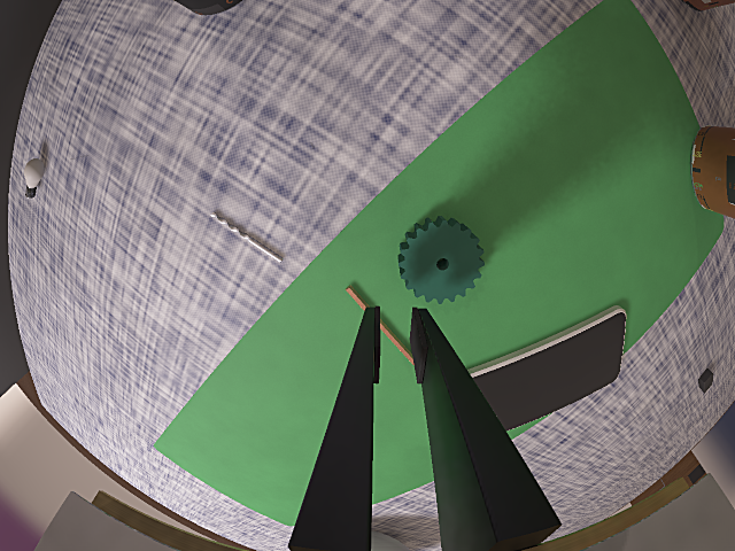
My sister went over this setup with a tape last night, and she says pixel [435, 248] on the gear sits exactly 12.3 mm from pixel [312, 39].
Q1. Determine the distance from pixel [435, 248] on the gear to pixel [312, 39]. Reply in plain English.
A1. 12.3 mm can't be right. It looks like about 12.3 cm.

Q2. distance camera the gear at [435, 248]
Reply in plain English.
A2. I'd say 13.9 cm.

